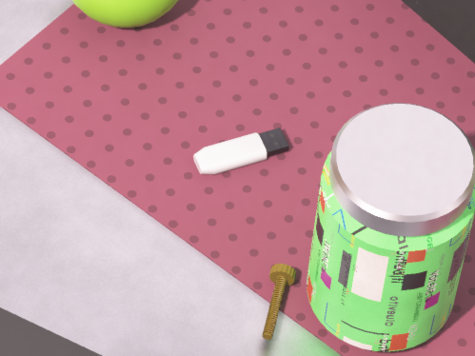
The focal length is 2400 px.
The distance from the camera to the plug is 1158 mm.
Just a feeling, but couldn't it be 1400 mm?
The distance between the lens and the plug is 1158 mm.
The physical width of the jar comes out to 68 mm.
